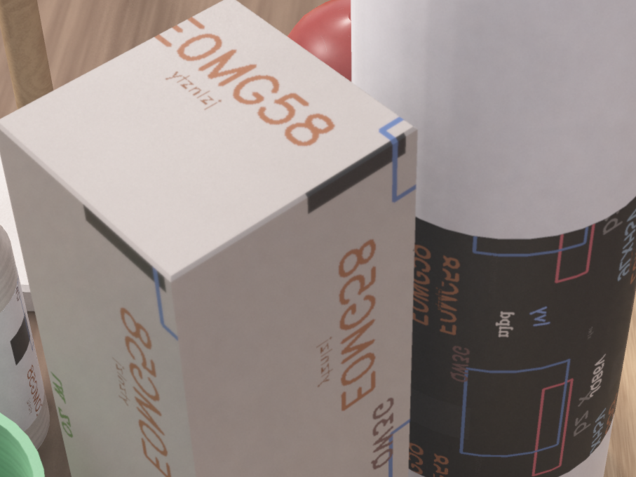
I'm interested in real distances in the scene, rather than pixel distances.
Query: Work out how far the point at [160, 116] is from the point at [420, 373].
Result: About 143 mm
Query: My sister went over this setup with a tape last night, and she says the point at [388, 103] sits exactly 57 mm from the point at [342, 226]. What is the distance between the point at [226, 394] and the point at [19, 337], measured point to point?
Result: About 179 mm
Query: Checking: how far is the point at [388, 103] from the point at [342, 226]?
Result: 57 mm
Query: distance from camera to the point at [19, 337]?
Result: About 543 mm
